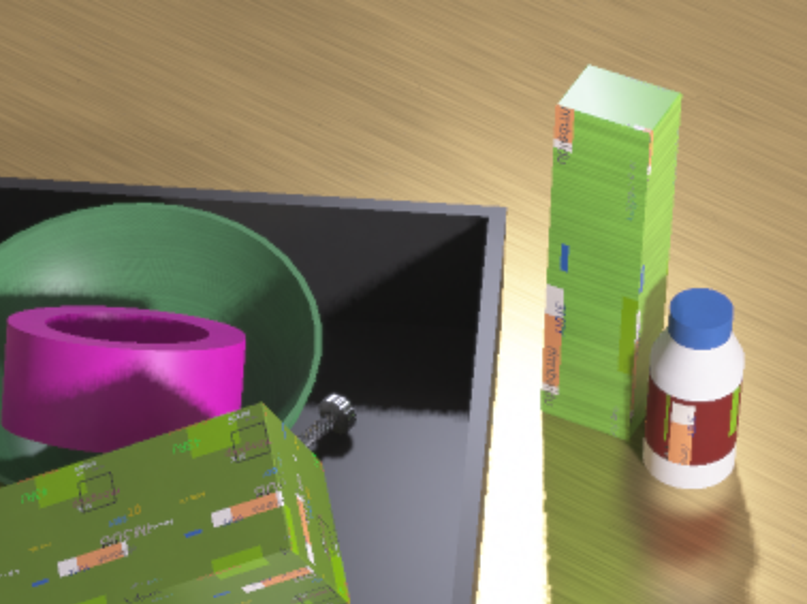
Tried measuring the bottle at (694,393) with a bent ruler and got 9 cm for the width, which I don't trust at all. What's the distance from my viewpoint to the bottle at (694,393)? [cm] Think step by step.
True size ≈ 4.2 cm
Edge pixels: (650, 384), (739, 392)
Apparent size = sqrt((739 - 650)^2 + (392 - 384)^2) = 89 px
Focal length ≈ 4180 px
Distance = focal length * true size / apparent size = 4180 * 4.2 / 89 = 197.3 cm
